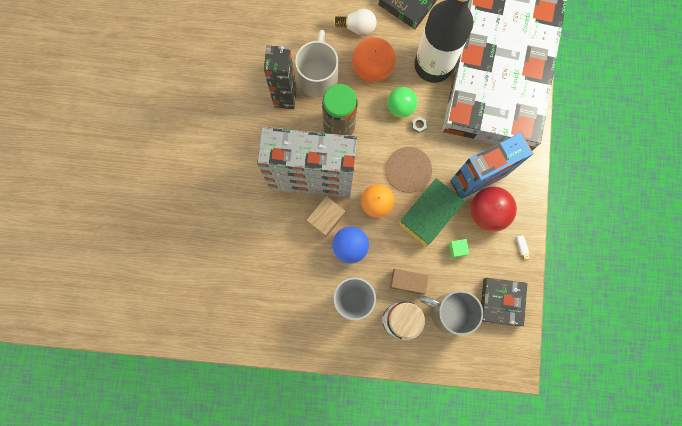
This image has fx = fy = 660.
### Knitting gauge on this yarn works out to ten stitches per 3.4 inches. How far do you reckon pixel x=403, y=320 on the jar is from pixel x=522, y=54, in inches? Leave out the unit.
21.6

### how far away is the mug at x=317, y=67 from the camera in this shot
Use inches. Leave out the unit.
49.9

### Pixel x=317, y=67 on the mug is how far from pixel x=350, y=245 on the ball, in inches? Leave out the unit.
14.3

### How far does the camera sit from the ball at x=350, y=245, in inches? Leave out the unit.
45.2

